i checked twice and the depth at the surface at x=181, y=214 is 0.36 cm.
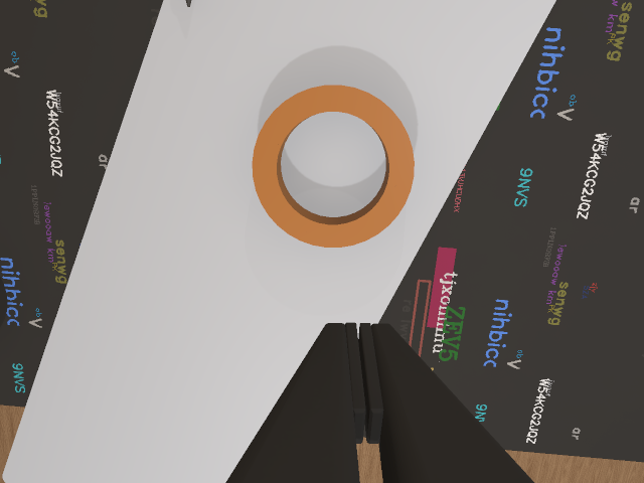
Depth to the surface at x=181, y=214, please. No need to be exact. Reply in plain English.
About 0.36m, going by the photo. Is 0.36 cm a typo?
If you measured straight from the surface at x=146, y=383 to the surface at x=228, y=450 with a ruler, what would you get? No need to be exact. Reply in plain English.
I'd say 0.09m.
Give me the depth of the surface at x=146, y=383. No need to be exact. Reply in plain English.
The surface at x=146, y=383 sits about 0.4m away.
